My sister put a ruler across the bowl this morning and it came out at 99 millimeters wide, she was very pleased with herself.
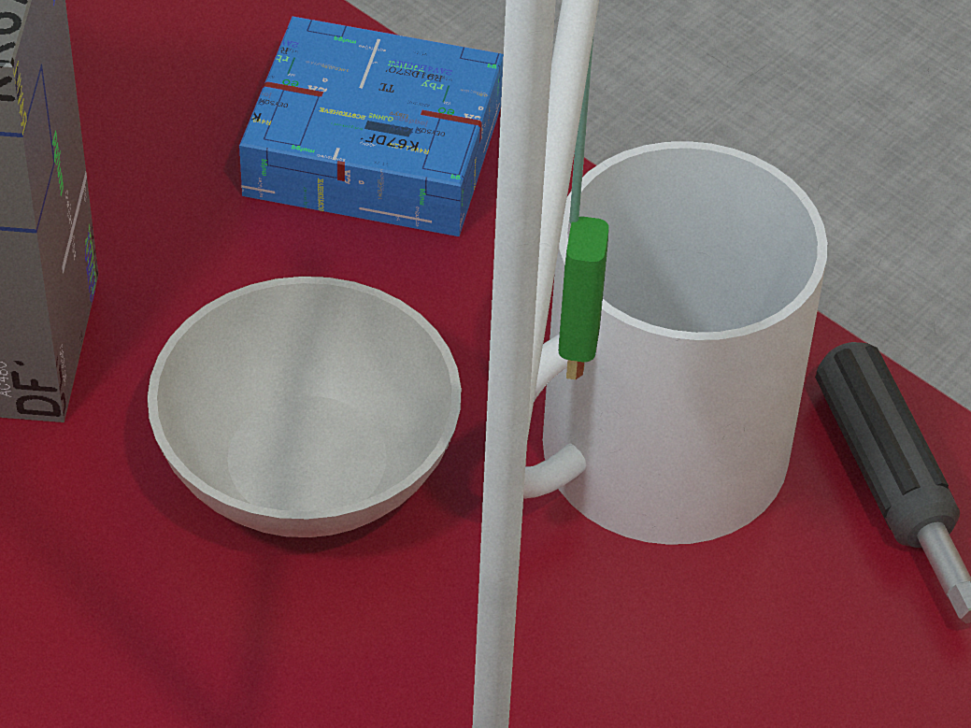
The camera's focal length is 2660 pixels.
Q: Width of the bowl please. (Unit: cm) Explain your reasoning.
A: True size ≈ 9.9 cm (as stated)
No estimate is needed, so the answer is 9.9 cm.
